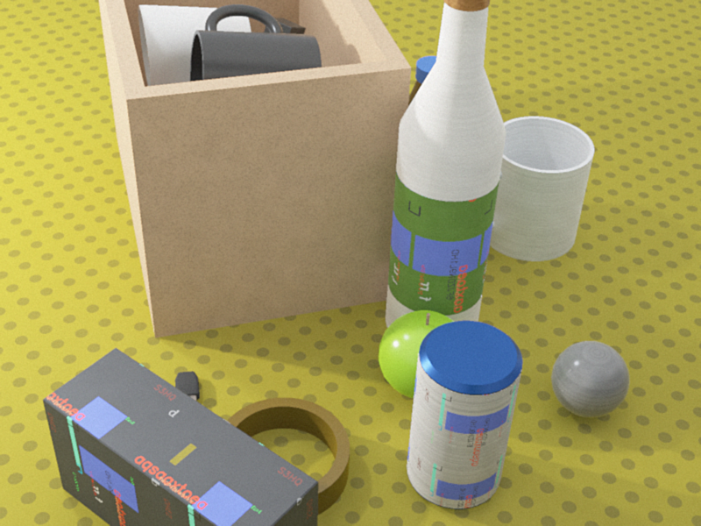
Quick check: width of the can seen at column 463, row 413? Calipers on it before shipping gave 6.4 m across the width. 6.4 m can't be right. It looks like about 6.4 cm.
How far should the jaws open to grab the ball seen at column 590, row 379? 5.5 cm
